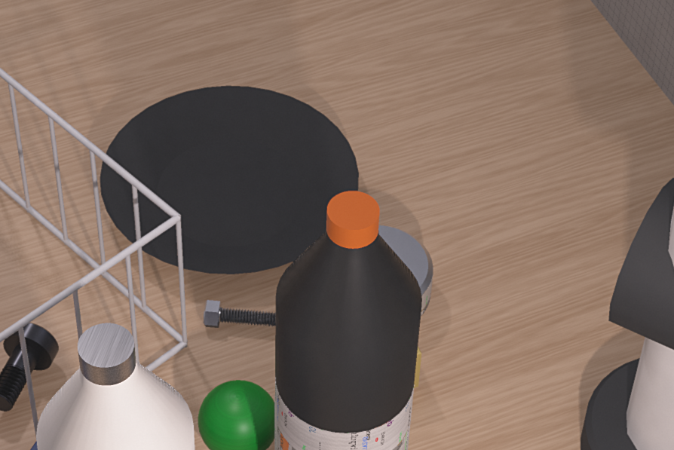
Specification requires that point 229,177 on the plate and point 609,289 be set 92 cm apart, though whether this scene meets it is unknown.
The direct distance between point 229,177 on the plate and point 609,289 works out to 31 cm.
